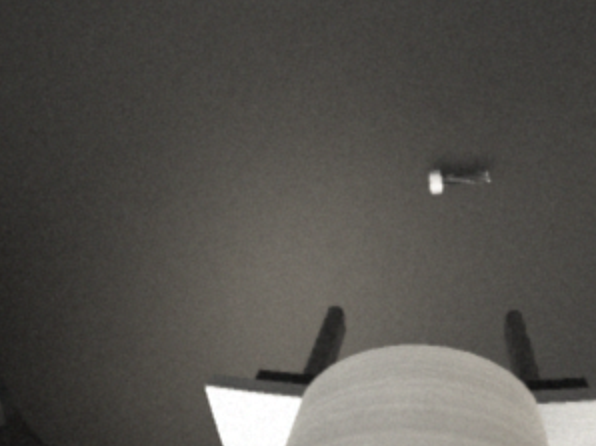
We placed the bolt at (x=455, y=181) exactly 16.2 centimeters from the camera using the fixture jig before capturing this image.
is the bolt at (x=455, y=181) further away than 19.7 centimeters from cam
No.
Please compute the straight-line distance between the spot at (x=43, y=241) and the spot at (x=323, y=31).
18 centimeters.
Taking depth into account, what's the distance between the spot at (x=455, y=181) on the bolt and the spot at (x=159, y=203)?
12.4 centimeters.
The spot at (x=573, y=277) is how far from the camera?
16.9 centimeters.
